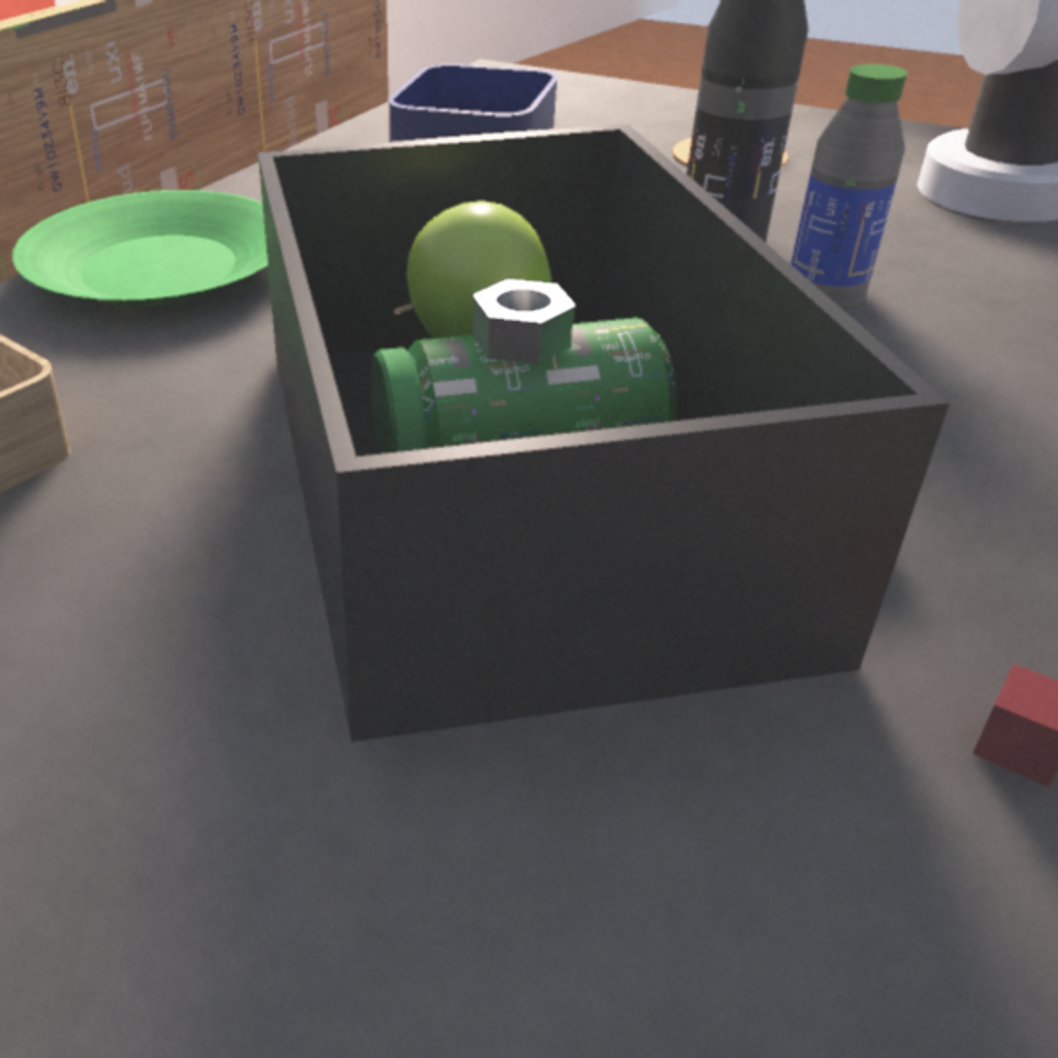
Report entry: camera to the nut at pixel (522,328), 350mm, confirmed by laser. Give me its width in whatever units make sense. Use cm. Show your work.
Distance from the camera ≈ 35.0 cm (as stated)
Edges: (473, 318), (571, 326)
Apparent size = √((571 - 473)² + (326 - 318)²) = 98 px
Focal length ≈ 1090 px
Real size = distance from the camera × apparent size / focal length = 35.0 × 98 / 1090 = 3.1 cm
